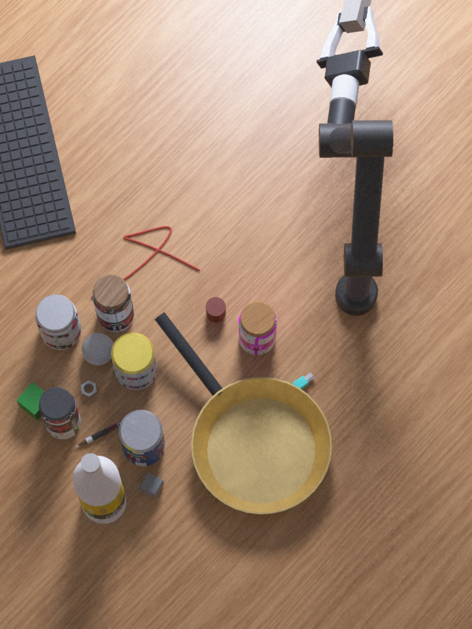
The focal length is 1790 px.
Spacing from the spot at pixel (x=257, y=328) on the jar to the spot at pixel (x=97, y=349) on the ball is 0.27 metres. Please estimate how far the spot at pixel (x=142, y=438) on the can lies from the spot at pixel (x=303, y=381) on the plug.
0.3 metres
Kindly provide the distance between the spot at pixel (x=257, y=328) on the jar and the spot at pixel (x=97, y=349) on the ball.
0.27 metres
